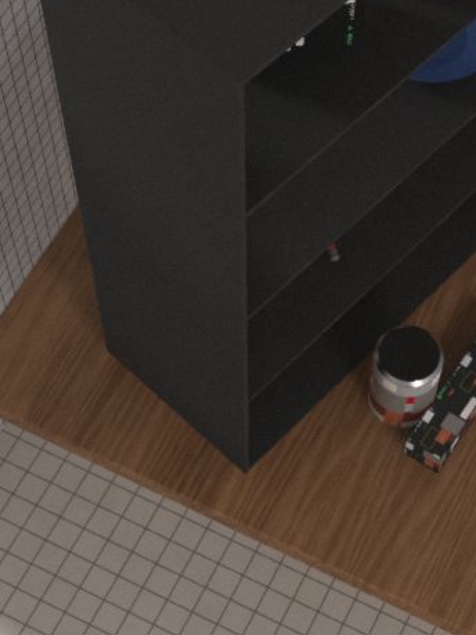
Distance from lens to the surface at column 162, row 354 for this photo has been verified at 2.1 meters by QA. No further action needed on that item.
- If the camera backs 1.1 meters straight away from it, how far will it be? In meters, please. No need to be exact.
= 3.2
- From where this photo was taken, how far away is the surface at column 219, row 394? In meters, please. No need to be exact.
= 2
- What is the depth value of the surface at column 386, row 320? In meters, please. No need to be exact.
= 2.3
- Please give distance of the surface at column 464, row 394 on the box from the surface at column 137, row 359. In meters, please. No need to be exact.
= 0.5
